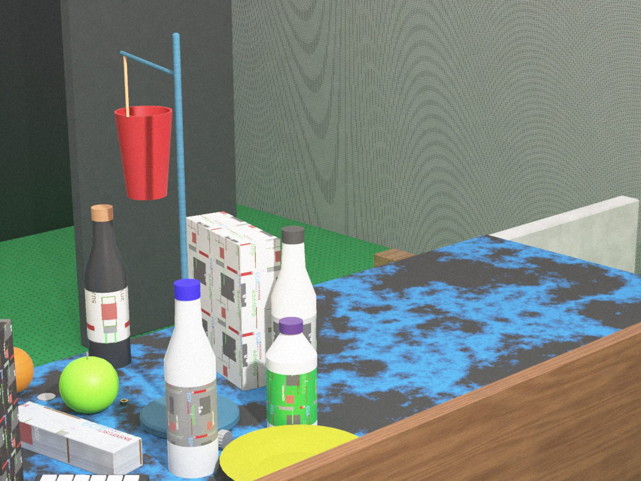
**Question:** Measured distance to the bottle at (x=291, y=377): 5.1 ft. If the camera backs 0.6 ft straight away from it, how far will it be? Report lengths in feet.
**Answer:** 5.7 ft

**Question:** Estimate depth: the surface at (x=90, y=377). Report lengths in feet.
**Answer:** 5.3 ft

